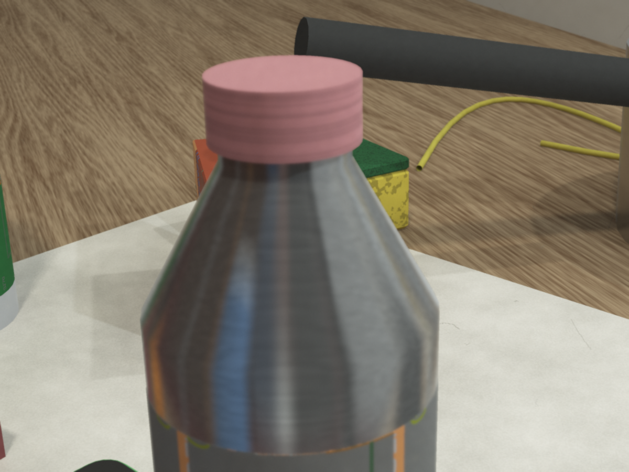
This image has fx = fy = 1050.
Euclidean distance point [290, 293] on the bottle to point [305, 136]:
0.028 m.
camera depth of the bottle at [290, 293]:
0.188 m.
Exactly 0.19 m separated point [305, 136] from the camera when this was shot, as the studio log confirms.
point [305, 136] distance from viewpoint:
0.19 m.
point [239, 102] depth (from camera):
0.189 m.
